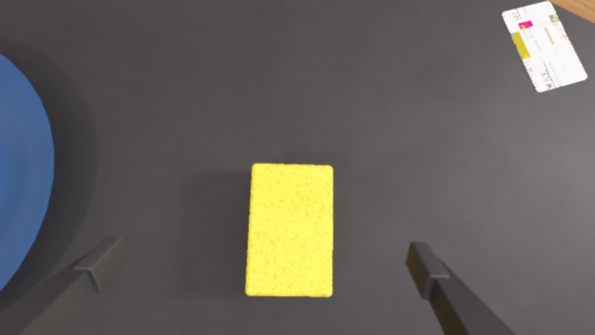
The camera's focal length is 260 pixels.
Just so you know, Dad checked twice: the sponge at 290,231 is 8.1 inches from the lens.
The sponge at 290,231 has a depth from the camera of 8.1 inches.
